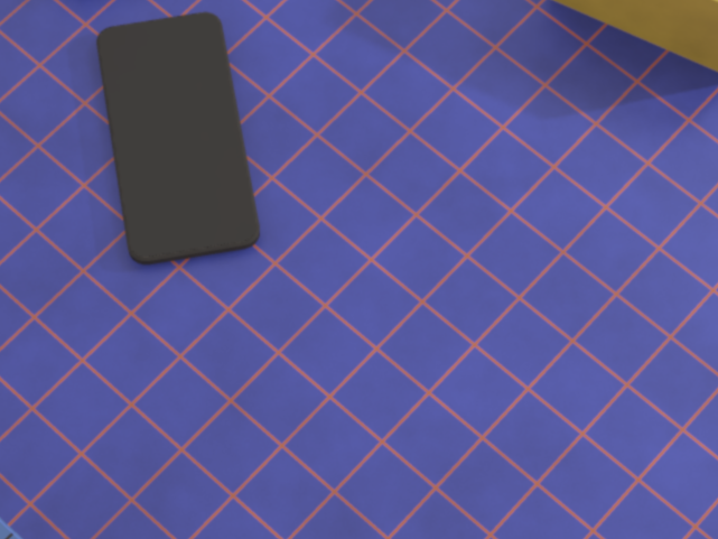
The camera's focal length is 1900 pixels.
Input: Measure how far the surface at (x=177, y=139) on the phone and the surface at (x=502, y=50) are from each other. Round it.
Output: 0.2 m
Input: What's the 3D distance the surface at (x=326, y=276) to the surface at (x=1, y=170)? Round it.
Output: 0.19 m
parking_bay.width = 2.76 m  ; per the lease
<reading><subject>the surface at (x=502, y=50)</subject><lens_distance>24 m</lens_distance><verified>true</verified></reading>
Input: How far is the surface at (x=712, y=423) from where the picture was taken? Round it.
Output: 1.01 m
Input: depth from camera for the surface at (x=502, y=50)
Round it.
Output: 24 m can't be right. It looks like about 1.1 m.
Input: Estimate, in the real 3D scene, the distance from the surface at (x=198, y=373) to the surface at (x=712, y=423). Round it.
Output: 0.27 m
